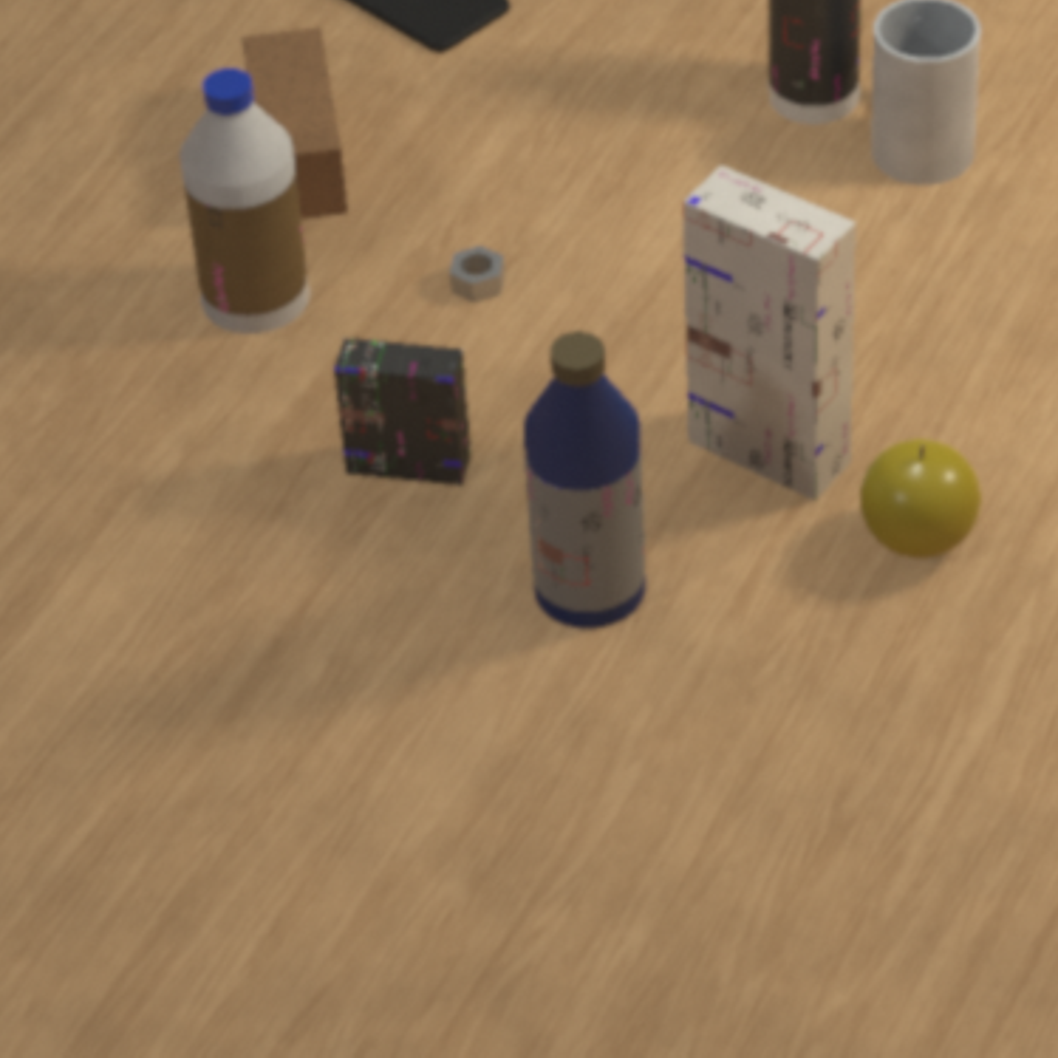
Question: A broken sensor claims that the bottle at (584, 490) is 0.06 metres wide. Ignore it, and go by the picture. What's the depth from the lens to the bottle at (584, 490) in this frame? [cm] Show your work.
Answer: Real size: about 6.3 cm
Edge pixels: (528, 481), (641, 477)
Size in pixels = sqrt((641 - 528)^2 + (481 - 477)^2) = 113 px
Focal length: about 3610 px
Distance from the camera = focal length * real size / size in pixels = 3610 * 6.3 / 113 = 201.3 cm
